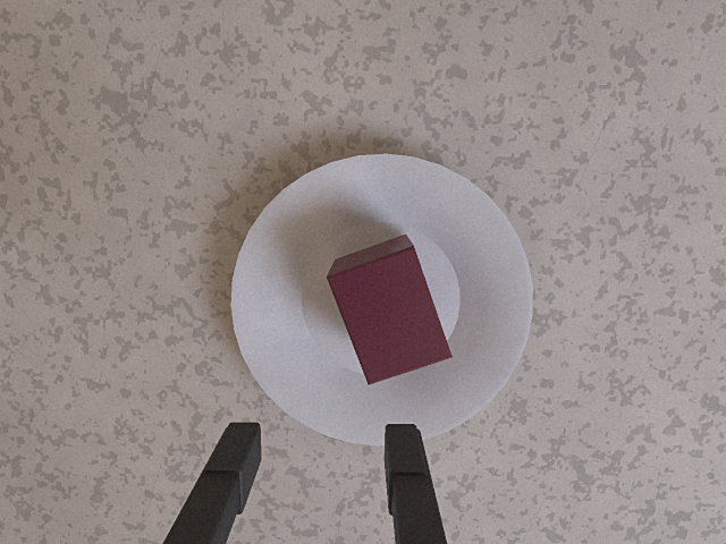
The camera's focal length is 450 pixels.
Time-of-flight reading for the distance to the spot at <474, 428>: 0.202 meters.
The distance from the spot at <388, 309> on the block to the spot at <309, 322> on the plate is 0.052 meters.
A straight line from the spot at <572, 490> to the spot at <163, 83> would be 0.249 meters long.
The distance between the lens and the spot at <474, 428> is 0.202 meters.
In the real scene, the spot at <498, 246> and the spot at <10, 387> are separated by 0.222 meters, point to point.
